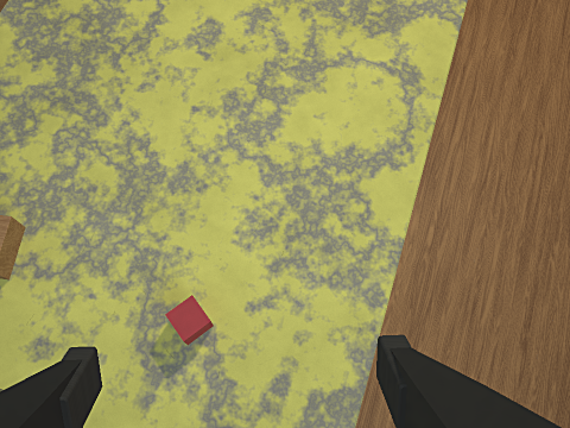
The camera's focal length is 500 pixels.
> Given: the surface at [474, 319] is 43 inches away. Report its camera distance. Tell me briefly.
43 inches, going by the figure you gave.
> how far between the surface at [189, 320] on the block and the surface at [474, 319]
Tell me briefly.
Straight line: 32.8 inches.
